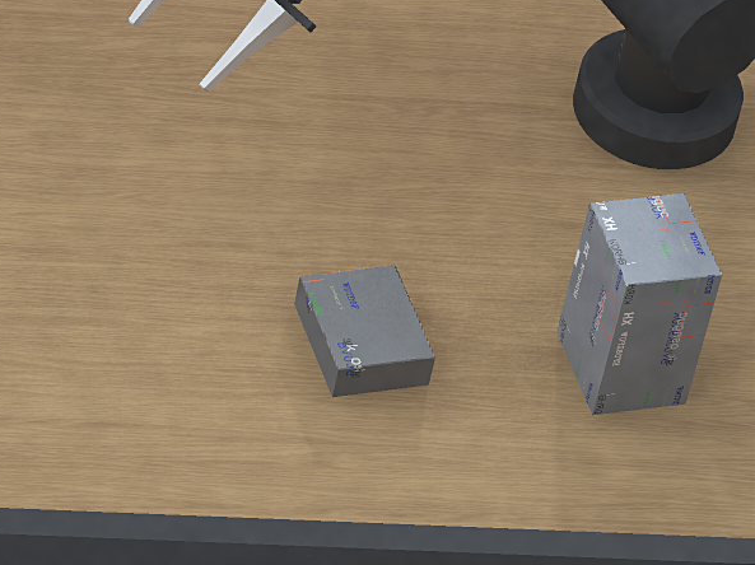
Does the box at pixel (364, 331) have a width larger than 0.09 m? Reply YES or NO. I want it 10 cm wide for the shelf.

NO

